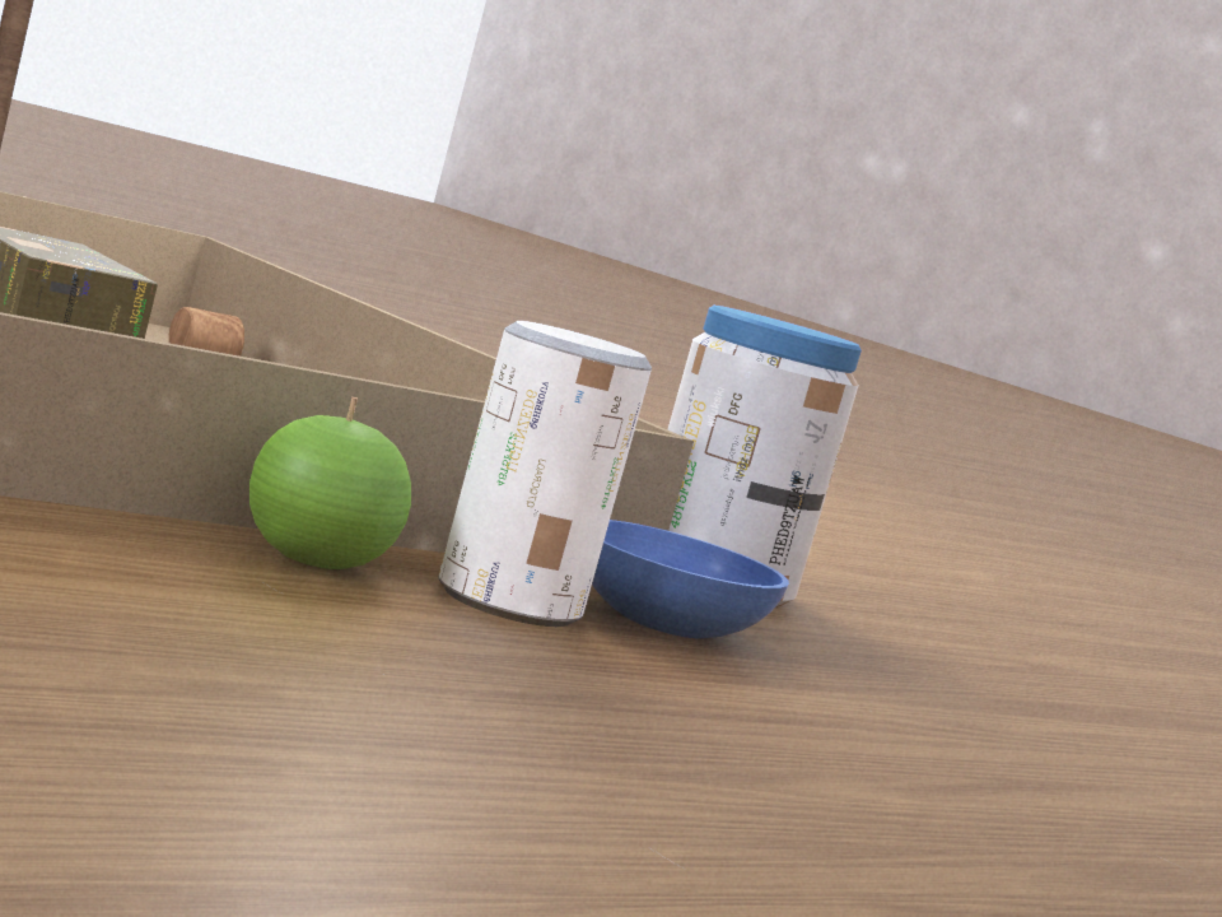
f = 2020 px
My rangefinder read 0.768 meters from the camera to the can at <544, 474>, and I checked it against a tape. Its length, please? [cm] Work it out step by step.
Depth ≈ 76.8 cm (given)
Edge pixels: (504, 618), (582, 334)
Size in the image = √((582 - 504)² + (618 - 334)²) = 295 px
Real size = depth · size in the image / focal length = 76.8 · 295 / 2020 = 11.2 cm
